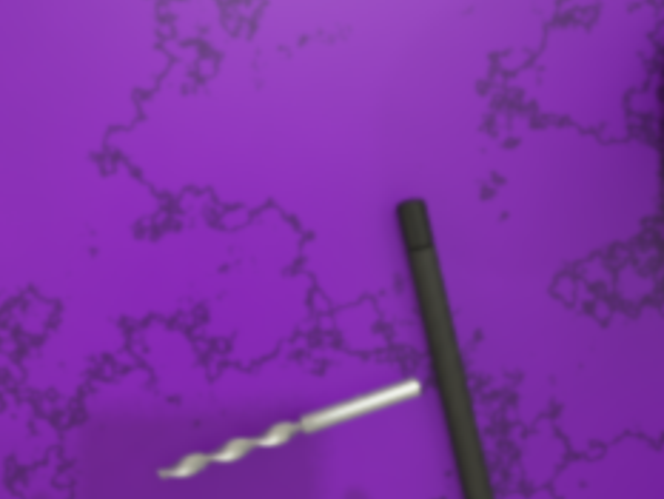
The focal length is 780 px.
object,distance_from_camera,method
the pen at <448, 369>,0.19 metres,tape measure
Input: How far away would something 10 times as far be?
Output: 1.9 metres.
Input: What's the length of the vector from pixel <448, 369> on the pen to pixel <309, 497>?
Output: 0.048 metres.
